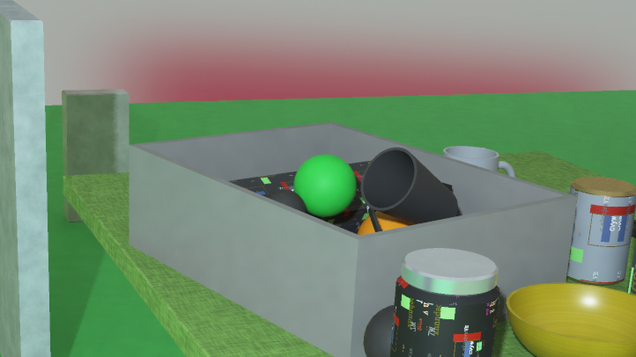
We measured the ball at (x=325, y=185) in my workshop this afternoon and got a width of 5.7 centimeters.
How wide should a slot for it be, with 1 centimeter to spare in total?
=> 6.7 centimeters
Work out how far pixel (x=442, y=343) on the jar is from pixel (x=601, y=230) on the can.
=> About 43 centimeters
